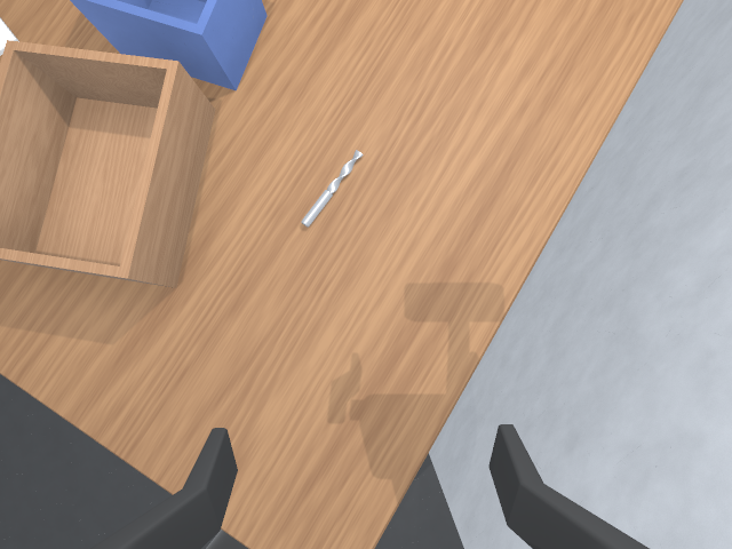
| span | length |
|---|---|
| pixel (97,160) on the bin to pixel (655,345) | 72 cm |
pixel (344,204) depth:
42 cm
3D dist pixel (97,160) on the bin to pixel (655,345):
72 cm
